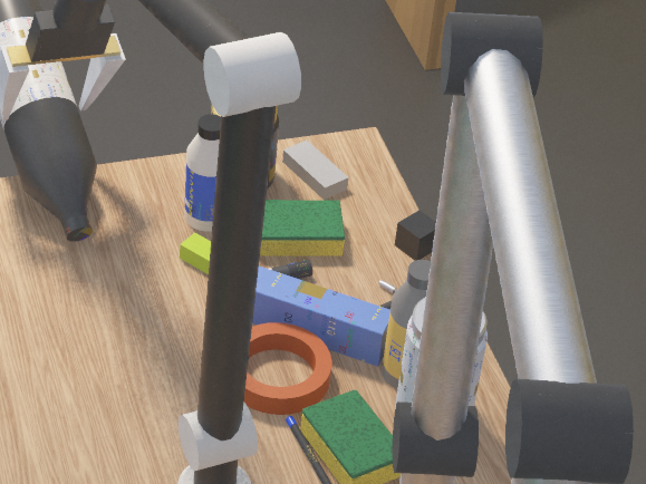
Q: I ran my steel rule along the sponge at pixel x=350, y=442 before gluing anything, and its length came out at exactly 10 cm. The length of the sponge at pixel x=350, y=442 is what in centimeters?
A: 10 cm
